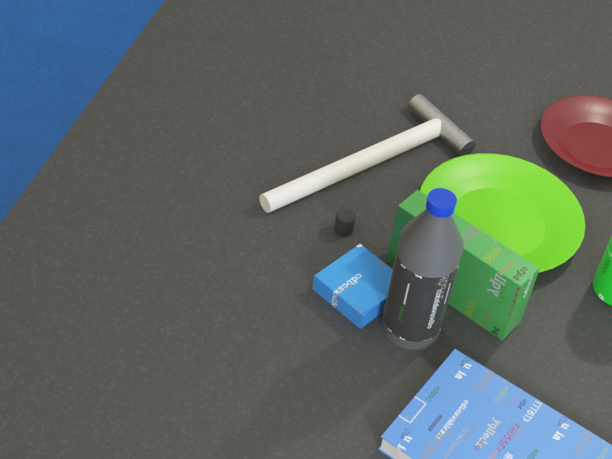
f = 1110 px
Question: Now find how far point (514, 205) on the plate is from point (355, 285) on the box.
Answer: Around 0.271 metres, point to point.

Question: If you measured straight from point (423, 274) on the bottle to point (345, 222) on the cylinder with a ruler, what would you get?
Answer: About 0.207 metres apart.

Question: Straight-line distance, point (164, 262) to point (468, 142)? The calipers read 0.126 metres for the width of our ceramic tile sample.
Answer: Roughly 0.439 metres.

